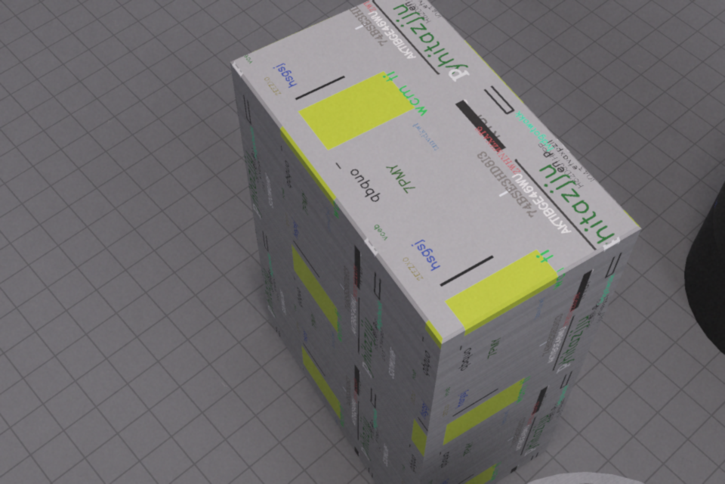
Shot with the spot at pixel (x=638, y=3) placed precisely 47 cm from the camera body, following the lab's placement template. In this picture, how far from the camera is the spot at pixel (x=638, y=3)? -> 47 cm
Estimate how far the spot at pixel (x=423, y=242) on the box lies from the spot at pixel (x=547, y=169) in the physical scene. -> 3.7 cm
